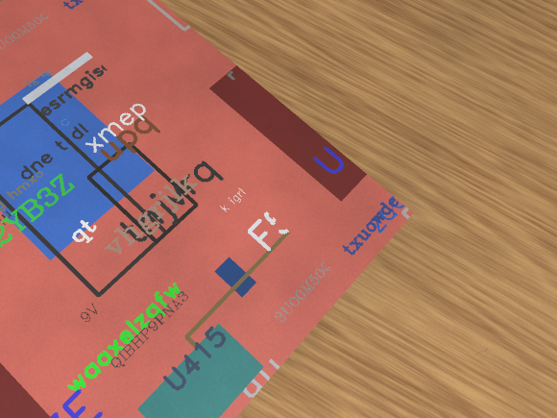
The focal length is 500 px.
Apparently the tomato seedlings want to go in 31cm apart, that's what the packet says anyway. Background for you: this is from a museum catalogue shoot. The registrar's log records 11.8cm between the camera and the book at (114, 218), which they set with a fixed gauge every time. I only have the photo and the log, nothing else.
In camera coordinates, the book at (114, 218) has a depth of 11.8cm.
